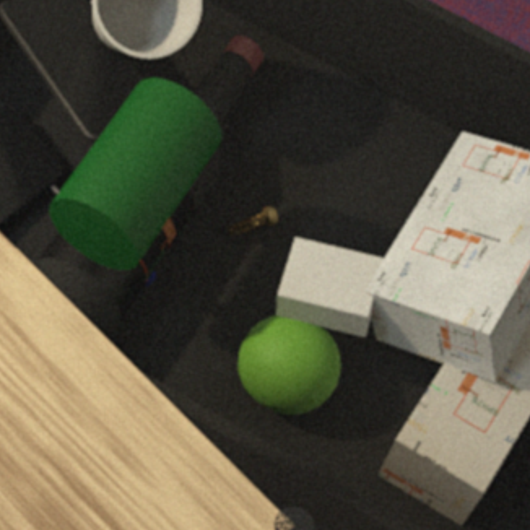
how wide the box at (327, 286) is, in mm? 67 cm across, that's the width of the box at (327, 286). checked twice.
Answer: 67 cm can't be right. It looks like about 67 mm.
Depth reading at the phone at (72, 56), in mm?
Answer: Around 1181 mm.
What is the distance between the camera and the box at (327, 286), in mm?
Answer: Maybe 1114 mm.
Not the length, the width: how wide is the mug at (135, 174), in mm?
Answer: It's about 68 mm across.
